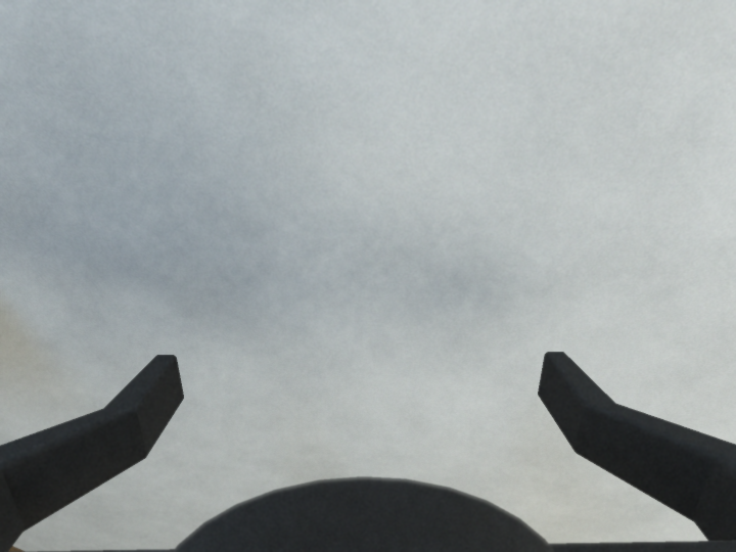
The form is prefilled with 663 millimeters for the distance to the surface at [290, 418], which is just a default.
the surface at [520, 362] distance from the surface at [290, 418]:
112 millimeters.
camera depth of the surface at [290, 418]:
204 millimeters.
